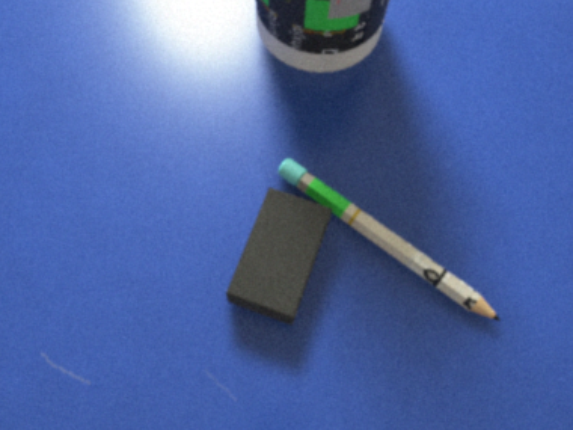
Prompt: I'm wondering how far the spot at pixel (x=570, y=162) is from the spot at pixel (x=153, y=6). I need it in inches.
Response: 9

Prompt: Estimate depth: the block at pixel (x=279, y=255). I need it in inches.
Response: 9.6

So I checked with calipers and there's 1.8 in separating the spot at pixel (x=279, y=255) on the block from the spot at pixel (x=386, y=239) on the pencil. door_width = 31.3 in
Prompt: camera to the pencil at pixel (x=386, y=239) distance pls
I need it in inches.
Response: 9.4

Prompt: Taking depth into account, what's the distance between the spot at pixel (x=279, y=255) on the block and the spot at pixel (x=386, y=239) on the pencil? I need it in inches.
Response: 1.8

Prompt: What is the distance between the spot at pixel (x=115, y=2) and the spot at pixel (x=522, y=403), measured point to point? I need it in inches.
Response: 10.1

